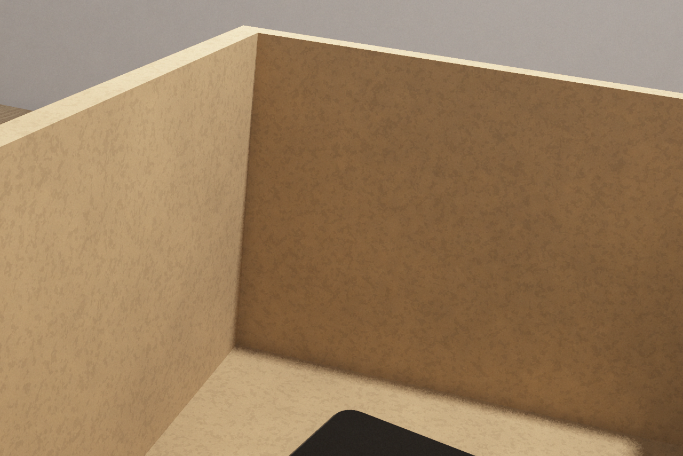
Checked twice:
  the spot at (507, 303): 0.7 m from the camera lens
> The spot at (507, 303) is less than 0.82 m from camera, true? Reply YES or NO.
YES
